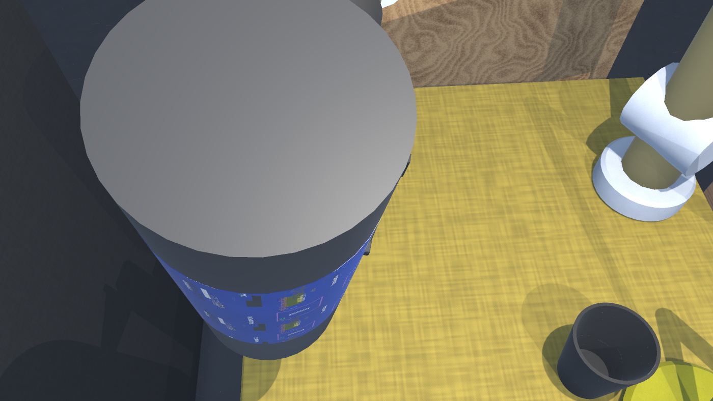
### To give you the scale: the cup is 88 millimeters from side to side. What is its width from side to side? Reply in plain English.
It's 88 millimeters, as stated.

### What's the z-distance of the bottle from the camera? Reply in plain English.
140 millimeters from the camera.

